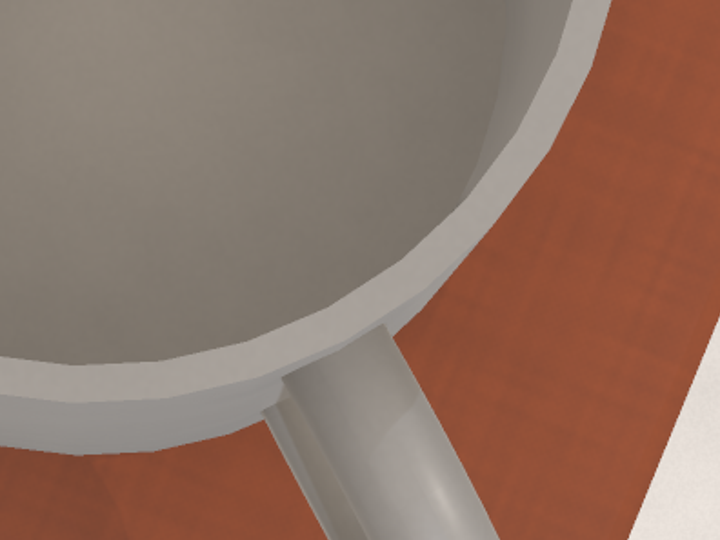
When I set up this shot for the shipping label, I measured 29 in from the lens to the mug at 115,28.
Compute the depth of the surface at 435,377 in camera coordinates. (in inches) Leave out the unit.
29.2
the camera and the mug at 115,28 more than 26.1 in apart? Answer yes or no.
yes
